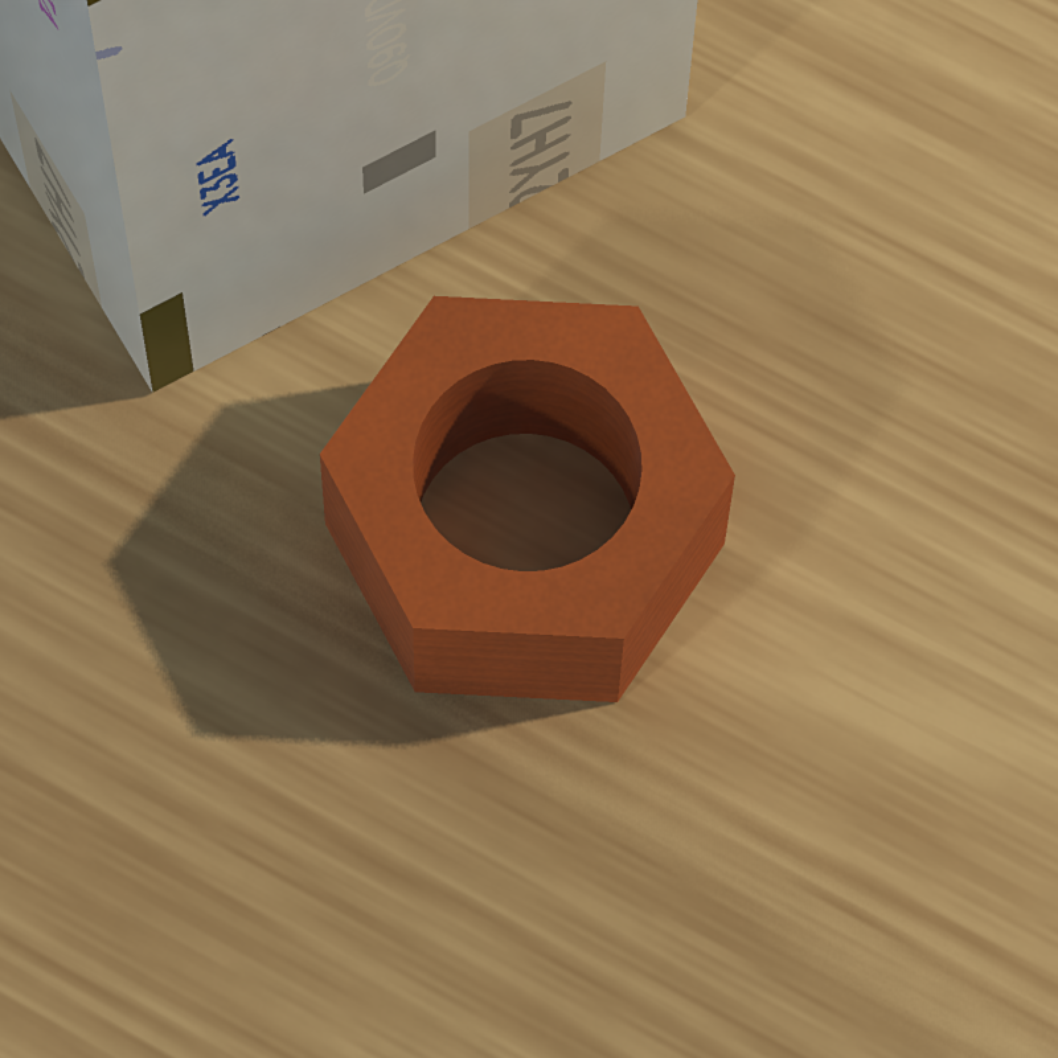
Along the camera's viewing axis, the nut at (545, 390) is 471 millimeters out.
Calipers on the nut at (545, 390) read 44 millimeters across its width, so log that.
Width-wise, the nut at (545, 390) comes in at 44 millimeters.
